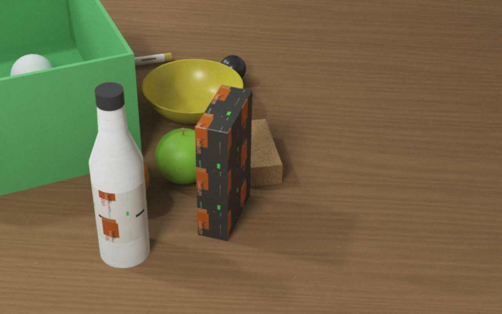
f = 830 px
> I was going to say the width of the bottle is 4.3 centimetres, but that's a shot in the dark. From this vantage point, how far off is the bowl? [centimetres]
Approx. 128.5 centimetres.
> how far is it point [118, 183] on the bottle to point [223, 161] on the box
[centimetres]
Approx. 12.4 centimetres.
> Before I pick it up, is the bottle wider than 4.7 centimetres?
Yes.
